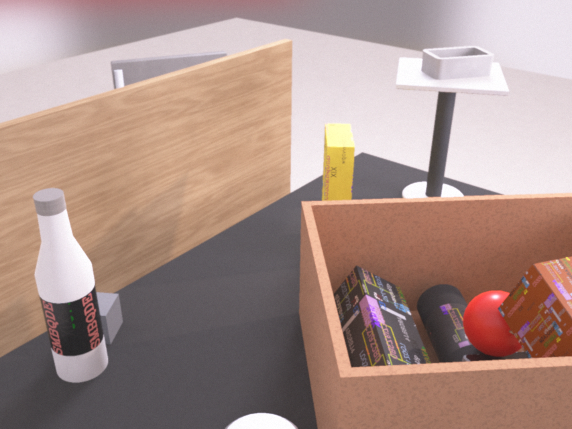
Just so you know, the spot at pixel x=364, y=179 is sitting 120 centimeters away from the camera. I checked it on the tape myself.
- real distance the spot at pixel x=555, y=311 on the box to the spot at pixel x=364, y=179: 67 centimeters
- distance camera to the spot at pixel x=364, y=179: 120 centimeters
